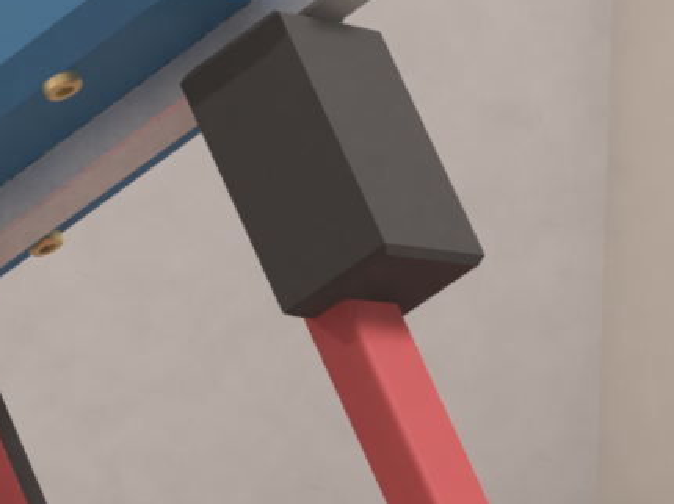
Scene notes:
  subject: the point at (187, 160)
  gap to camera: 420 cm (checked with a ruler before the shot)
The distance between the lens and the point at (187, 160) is 420 cm.
